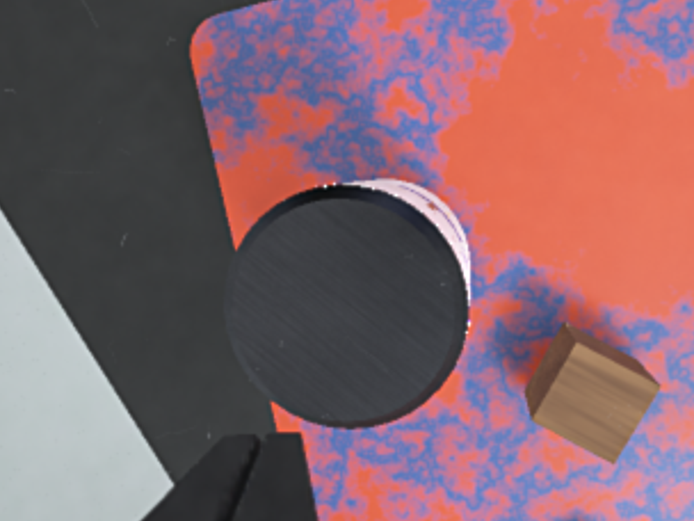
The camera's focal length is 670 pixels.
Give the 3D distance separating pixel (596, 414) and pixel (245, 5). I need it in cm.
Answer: 22.9 cm
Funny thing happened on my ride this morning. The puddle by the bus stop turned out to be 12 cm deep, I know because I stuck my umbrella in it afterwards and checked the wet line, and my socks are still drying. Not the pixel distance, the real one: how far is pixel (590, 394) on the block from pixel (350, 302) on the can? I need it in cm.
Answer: 12.1 cm
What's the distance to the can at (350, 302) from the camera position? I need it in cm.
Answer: 19.5 cm
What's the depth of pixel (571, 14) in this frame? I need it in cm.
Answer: 27.4 cm
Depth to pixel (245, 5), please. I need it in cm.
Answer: 30 cm
